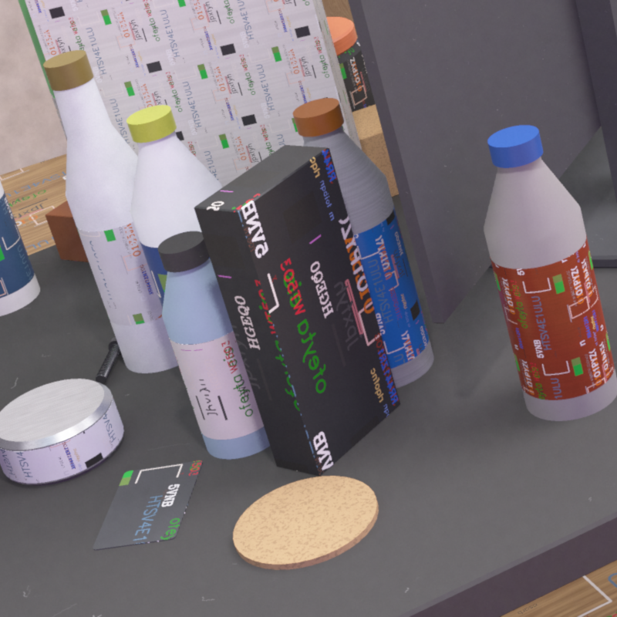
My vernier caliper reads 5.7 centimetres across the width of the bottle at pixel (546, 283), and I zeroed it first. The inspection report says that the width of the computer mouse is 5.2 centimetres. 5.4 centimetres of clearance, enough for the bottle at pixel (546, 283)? No
